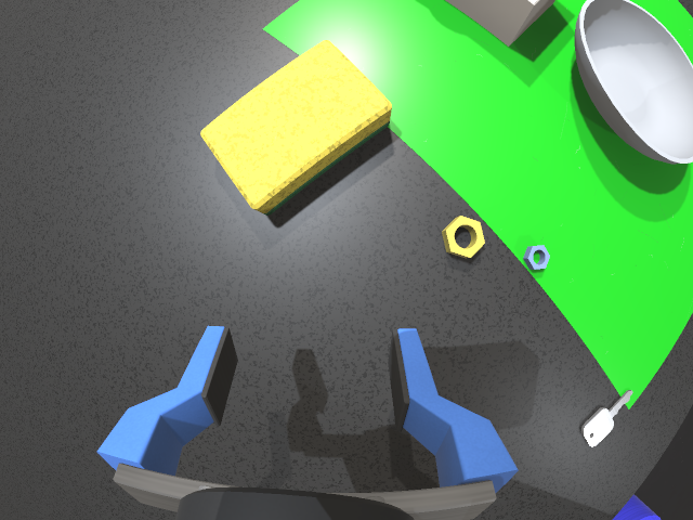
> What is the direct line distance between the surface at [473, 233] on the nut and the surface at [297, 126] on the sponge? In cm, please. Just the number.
10.5
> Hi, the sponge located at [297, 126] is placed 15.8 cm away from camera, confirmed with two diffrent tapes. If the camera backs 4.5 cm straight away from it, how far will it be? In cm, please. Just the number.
20.3
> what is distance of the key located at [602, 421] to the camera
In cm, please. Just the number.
16.8
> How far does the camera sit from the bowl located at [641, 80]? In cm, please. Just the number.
16.6
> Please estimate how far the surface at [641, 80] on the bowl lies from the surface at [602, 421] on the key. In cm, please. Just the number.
24.7
